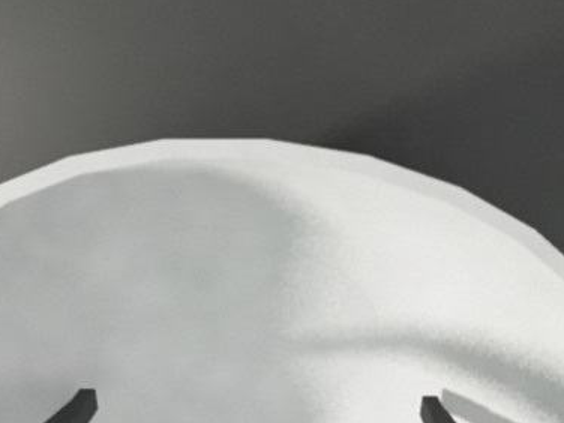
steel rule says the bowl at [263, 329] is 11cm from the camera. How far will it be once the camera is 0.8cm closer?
10.2cm

